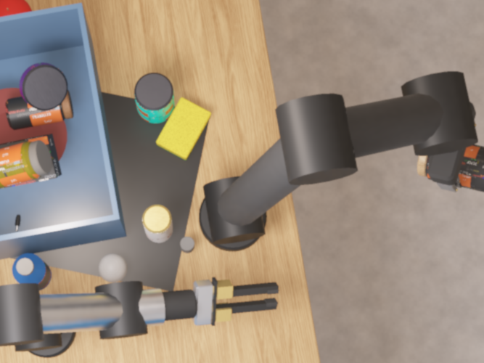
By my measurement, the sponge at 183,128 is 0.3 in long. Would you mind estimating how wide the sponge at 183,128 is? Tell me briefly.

Approximately 0.2 ft.

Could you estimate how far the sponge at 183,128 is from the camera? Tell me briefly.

Looks like 7.4 ft.

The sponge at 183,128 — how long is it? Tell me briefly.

That 0.3 in doesn't fit this picture. I'd estimate 0.3 ft.

